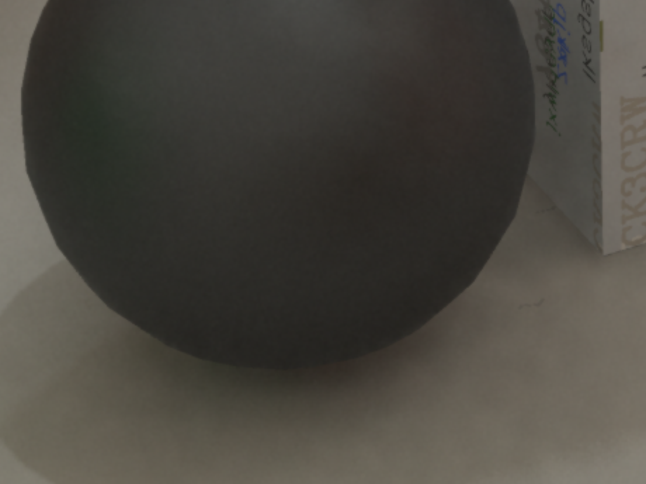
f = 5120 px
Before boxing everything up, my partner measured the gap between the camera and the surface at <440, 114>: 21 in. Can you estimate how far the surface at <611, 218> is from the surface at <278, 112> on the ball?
2.4 in
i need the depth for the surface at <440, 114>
21 in
